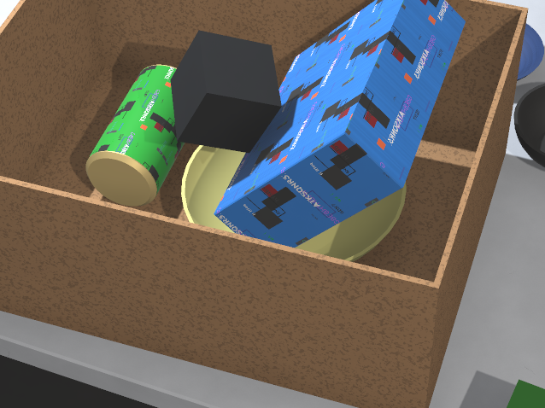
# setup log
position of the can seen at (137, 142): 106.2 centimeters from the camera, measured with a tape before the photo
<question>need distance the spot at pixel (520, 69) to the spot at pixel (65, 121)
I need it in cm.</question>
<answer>approx. 43.6 centimeters</answer>
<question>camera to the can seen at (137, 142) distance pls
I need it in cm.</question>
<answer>106.2 centimeters</answer>
